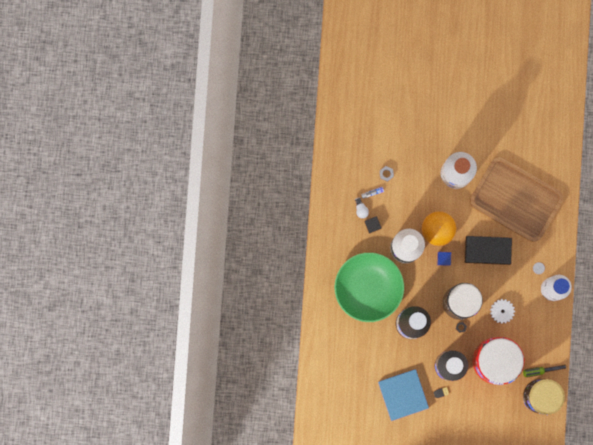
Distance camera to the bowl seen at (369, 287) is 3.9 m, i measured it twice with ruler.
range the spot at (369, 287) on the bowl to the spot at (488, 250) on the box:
0.24 m
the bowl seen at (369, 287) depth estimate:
3.9 m
